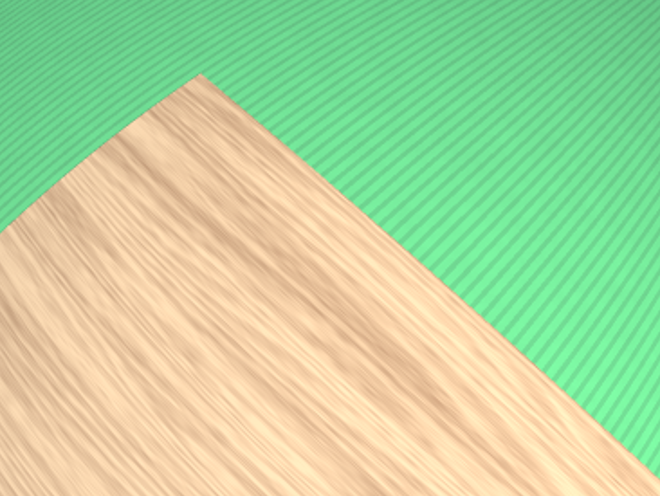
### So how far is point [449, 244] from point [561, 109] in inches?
19.6 inches

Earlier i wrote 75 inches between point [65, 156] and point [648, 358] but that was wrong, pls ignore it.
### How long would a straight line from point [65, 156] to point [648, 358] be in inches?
50.9 inches

